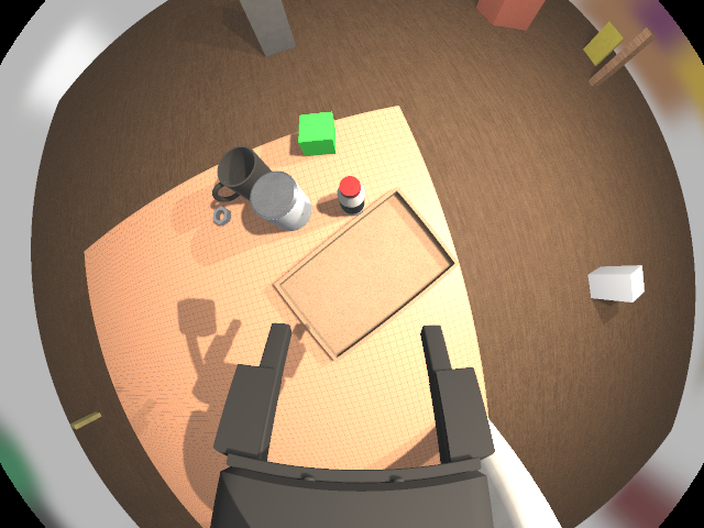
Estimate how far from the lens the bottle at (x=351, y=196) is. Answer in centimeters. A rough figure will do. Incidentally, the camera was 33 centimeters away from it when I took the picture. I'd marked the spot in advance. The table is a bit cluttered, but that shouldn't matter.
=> 33
